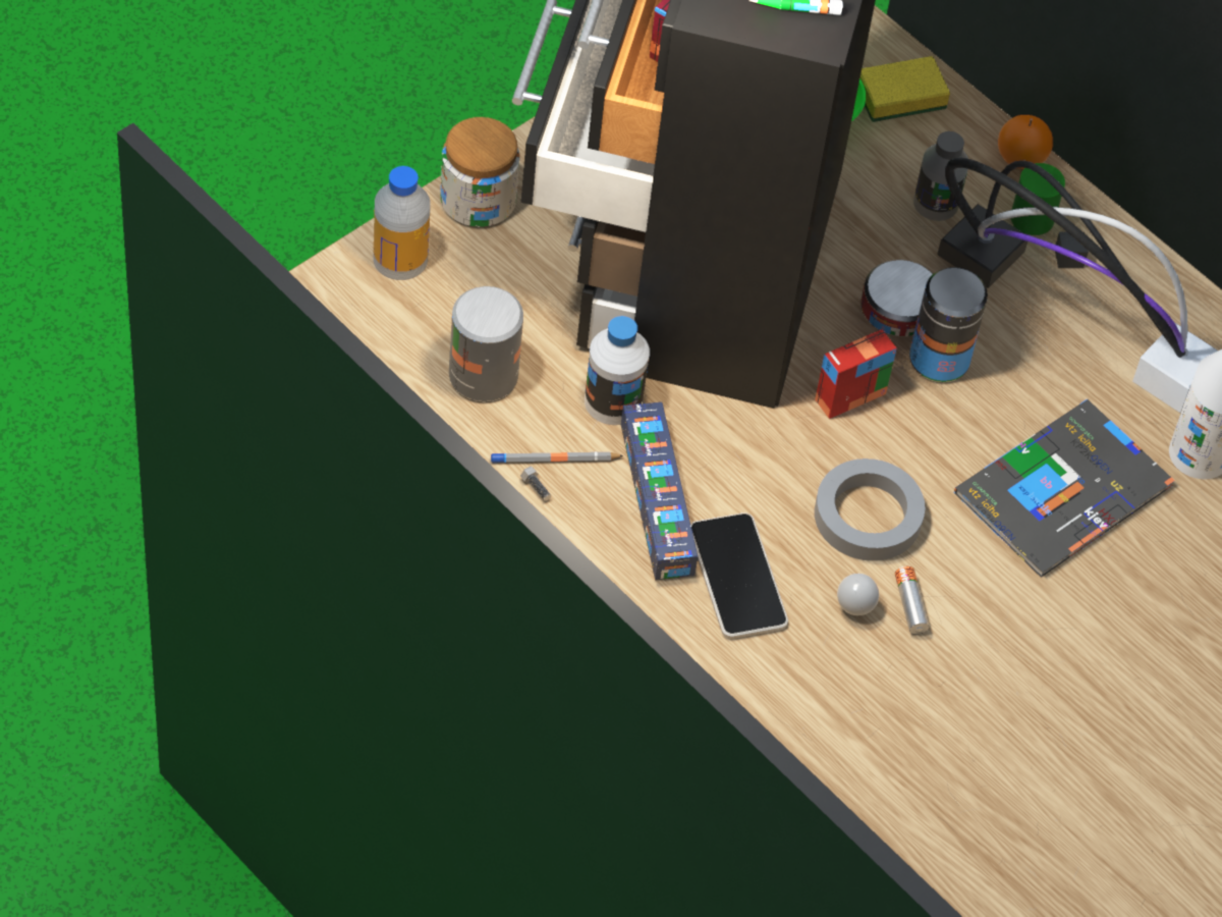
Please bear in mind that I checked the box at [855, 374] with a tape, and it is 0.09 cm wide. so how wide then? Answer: Roughly 0.09 m. The 0.09 cm figure must have the wrong number or unit.
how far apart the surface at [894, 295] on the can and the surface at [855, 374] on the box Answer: I get 0.14 m.
